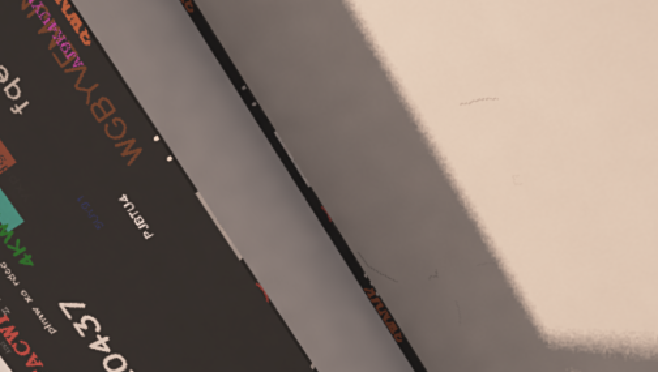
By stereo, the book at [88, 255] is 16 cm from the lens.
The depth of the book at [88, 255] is 16 cm.
